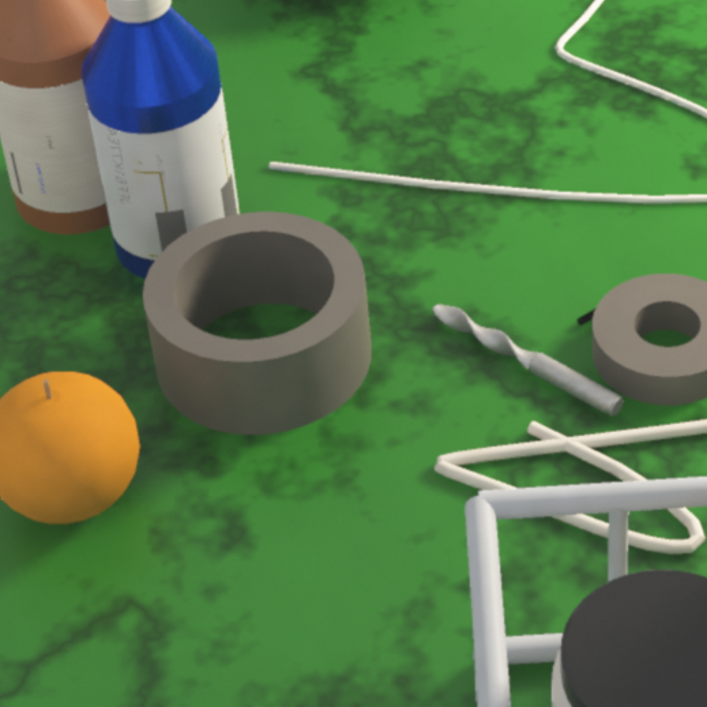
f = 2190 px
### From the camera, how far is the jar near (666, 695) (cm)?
75.5 cm.

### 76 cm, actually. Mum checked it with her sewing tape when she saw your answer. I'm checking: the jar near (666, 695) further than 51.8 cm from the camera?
Yes.

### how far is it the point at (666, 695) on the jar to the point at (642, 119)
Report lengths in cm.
50 cm.

